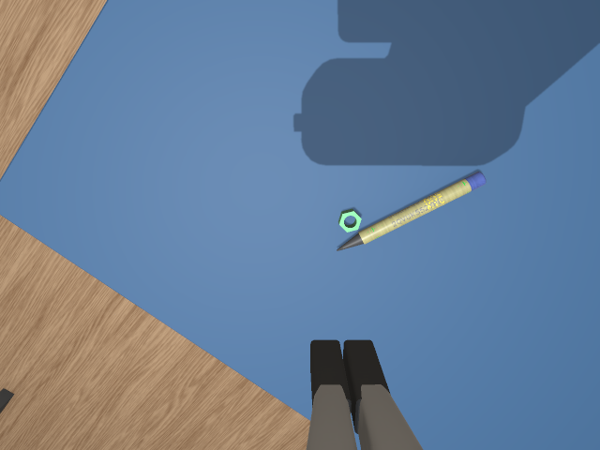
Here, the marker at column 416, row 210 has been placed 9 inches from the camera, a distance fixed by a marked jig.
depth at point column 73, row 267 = 42 inches
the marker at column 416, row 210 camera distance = 9 inches
